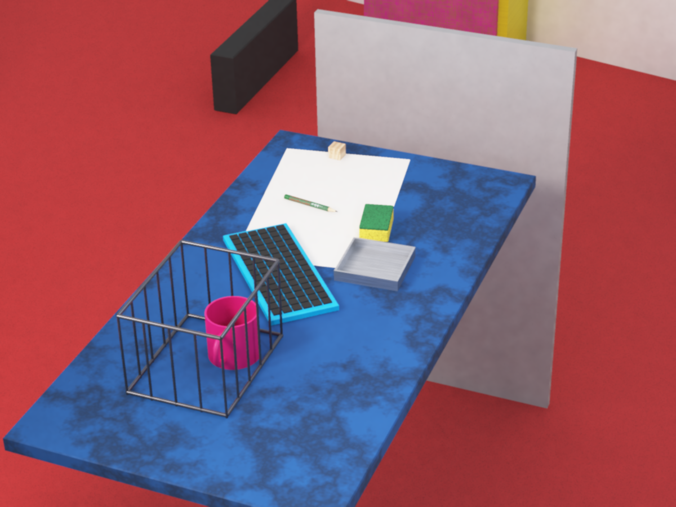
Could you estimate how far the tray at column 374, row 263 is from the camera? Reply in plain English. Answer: Measured from the camera, the tray at column 374, row 263 is 2.78 meters away.
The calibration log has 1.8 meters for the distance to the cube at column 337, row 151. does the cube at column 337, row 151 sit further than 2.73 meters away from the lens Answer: no
